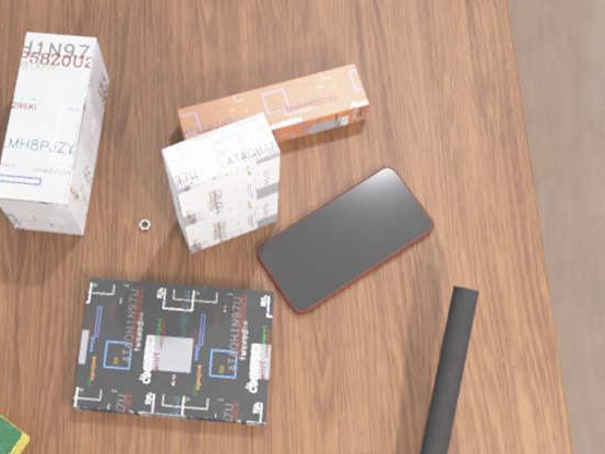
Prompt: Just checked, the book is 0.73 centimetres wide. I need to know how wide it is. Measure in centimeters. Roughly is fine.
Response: That 0.73 centimetres doesn't fit this picture. I'd estimate 12 centimetres.

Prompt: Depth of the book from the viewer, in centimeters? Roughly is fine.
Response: 97 centimetres

